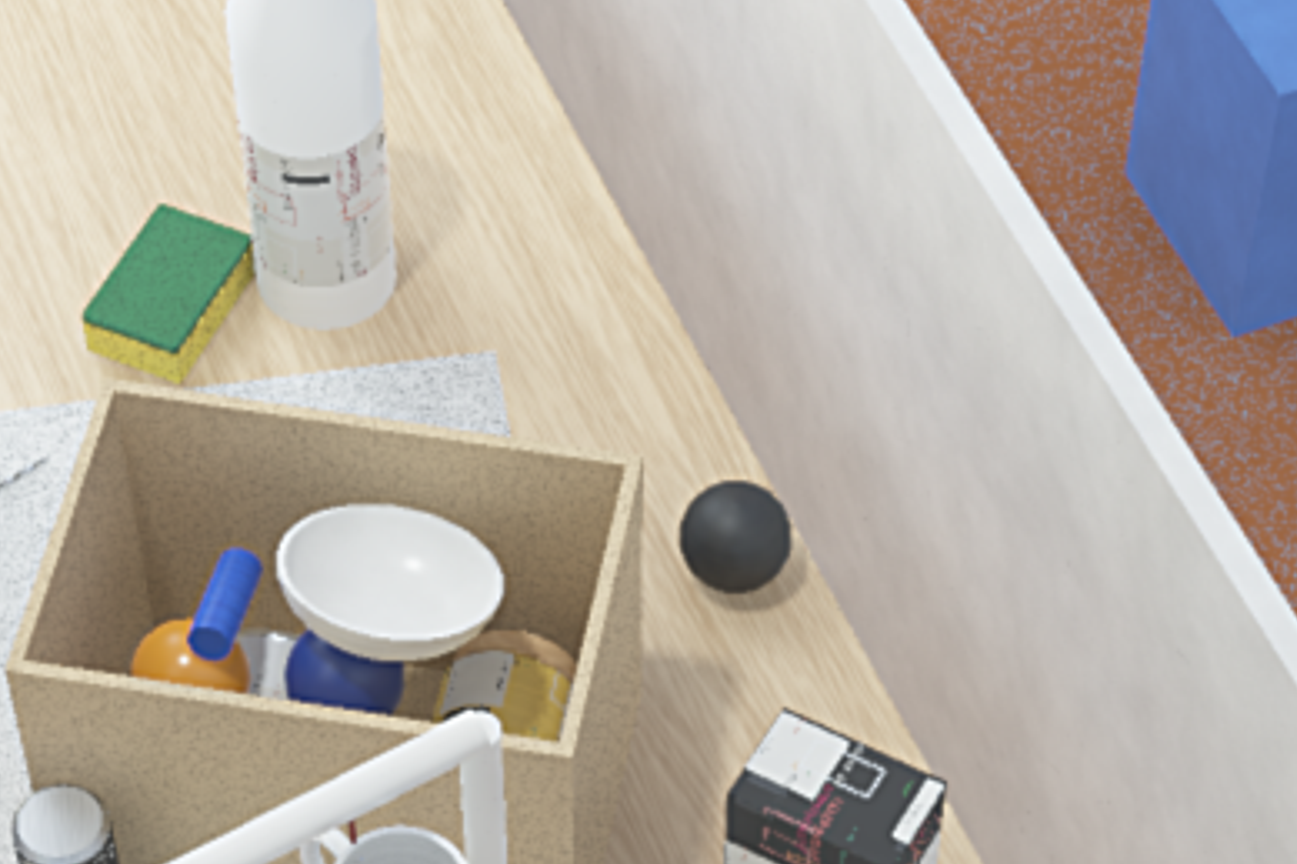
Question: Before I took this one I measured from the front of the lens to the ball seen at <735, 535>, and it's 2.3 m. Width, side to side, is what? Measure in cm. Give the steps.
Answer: Depth ≈ 230.0 cm (as stated)
Edges: (681, 537), (791, 537)
Size in the image = 791 - 681 = 110 px
Focal length ≈ 3910 px
Real size = depth × size in the image / focal length = 230.0 × 110 / 3910 = 6.5 cm
